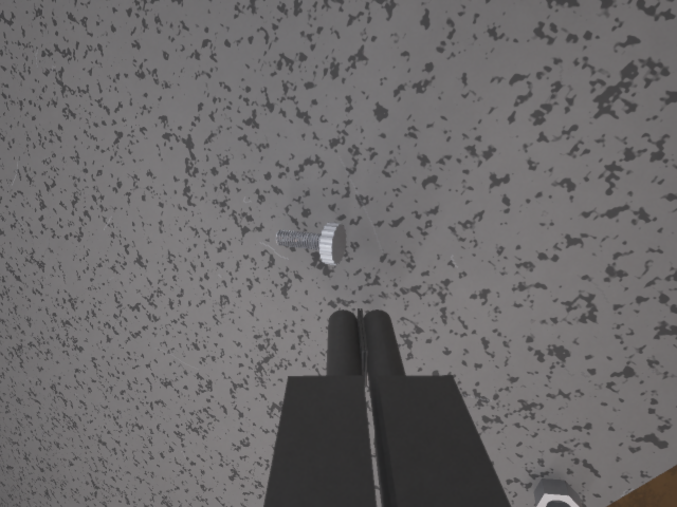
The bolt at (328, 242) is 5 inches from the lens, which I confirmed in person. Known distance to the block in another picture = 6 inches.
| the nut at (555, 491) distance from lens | 5 inches |
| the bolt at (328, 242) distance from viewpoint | 5 inches |
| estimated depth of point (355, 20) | 5 inches |
